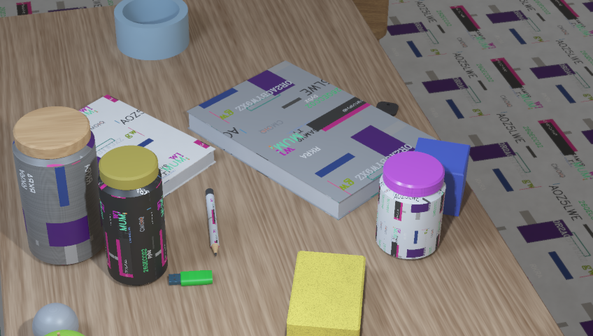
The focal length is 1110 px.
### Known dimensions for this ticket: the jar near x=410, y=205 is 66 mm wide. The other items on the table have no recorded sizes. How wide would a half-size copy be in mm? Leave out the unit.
33

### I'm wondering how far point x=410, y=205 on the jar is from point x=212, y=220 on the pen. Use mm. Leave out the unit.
219

